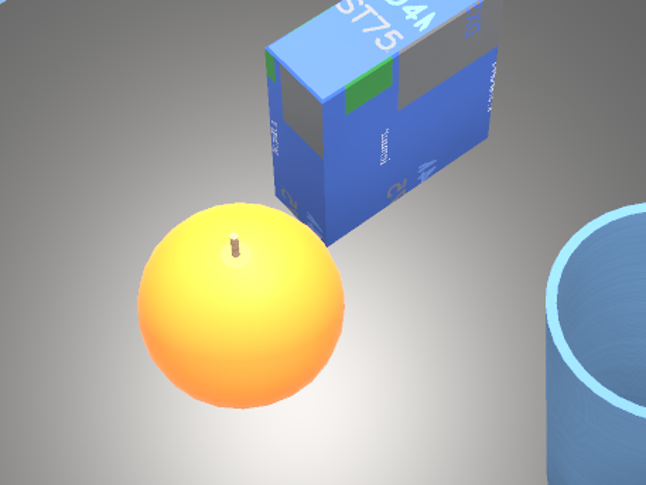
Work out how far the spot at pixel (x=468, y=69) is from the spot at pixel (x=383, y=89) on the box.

The distance is about 4.3 cm.

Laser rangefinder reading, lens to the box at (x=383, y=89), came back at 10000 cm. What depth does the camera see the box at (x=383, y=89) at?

Roughly 52.7 cm. The 10000 cm figure must have the wrong number or unit.

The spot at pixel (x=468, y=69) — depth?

Somewhere near 55.6 cm.

